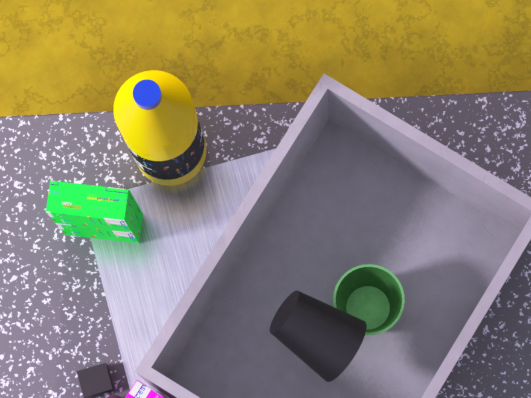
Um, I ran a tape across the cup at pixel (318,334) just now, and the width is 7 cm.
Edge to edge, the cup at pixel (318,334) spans 7 cm.
